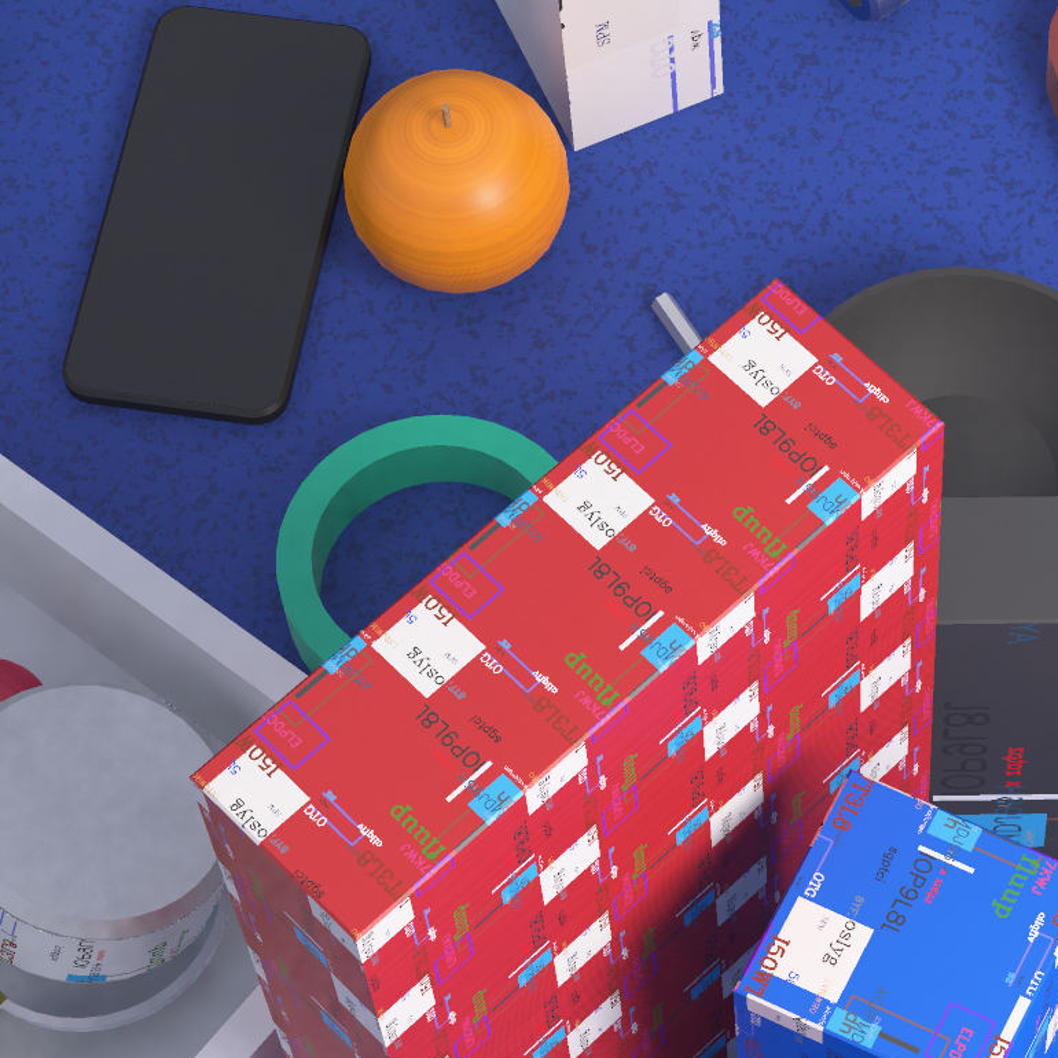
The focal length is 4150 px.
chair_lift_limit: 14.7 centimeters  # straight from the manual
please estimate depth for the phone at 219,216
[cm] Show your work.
True size ≈ 7.4 cm
Endpoints: (111, 188), (327, 241)
Apparent size = √((327 − 111)² + (241 − 188)²) = 222 px
Distance = focal length × true size / apparent size = 4150 × 7.4 / 222 = 138.3 cm
